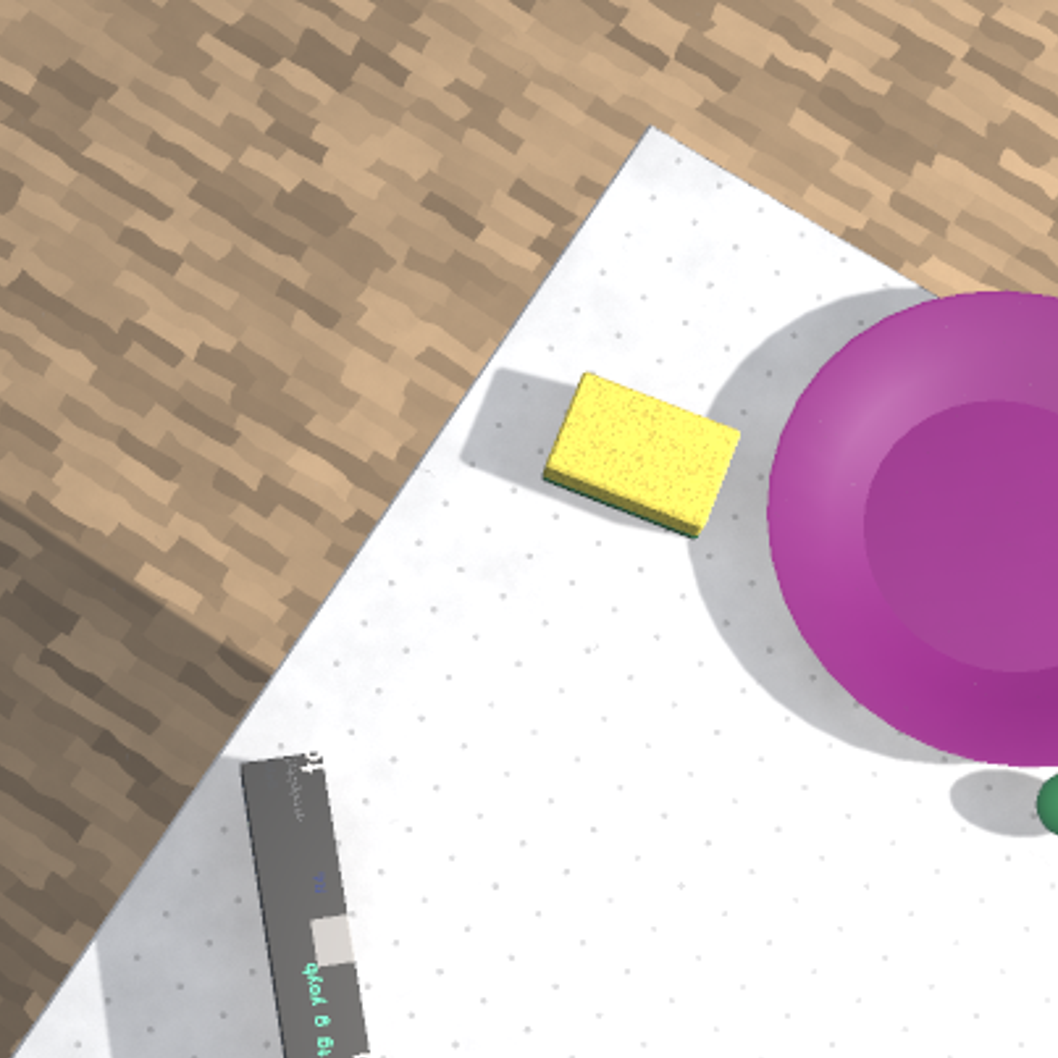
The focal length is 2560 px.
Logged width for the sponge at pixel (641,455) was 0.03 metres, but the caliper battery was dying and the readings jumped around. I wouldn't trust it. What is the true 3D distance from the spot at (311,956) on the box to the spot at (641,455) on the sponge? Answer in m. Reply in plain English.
A straight line from the spot at (311,956) on the box to the spot at (641,455) on the sponge would be 0.32 metres long.
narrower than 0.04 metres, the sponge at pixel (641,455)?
no
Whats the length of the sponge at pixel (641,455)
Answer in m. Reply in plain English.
The overall length of the sponge at pixel (641,455) works out to 0.09 metres.
